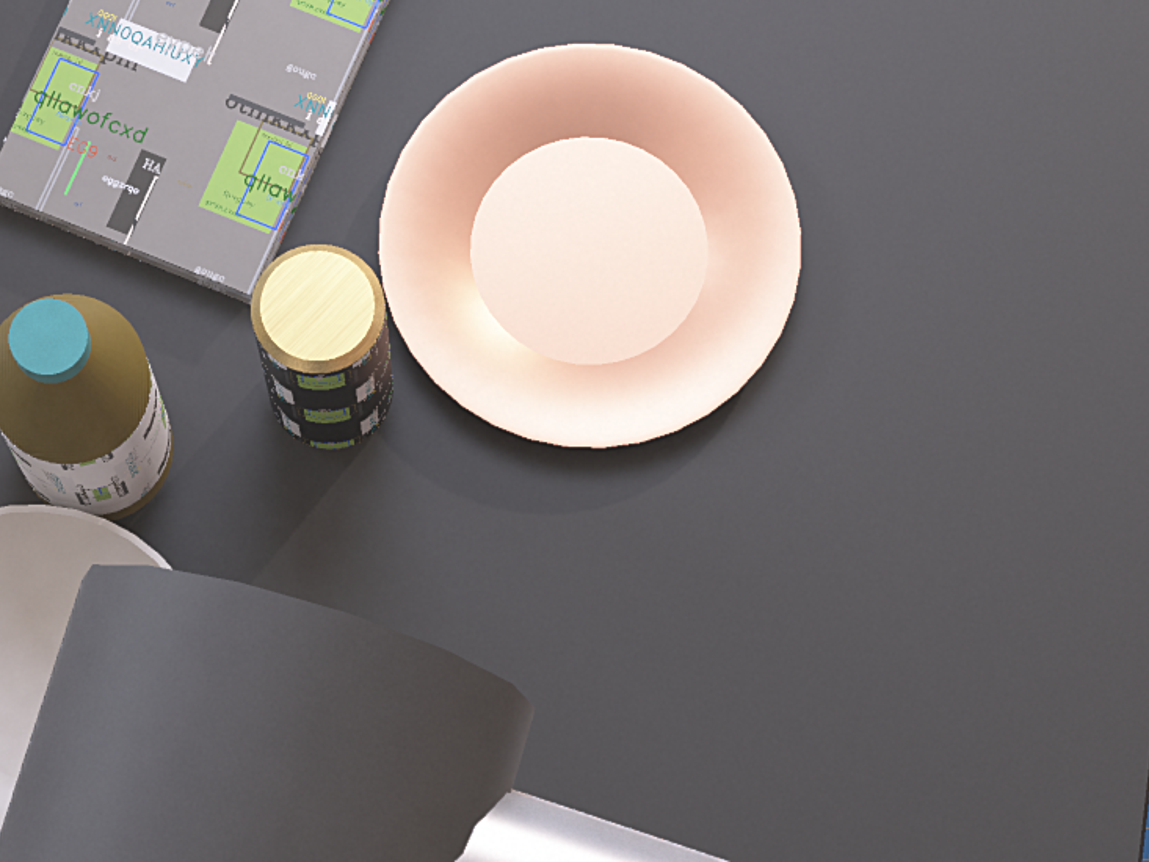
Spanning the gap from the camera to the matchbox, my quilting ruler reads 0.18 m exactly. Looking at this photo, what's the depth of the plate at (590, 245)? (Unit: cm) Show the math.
Real size ≈ 18.0 cm
Opposite edges: (380, 245), (800, 245)
Apparent size = 800 - 380 = 420 px
Focal length ≈ 3600 px
Depth = focal length * real size / apparent size = 3600 * 18.0 / 420 = 154.3 cm
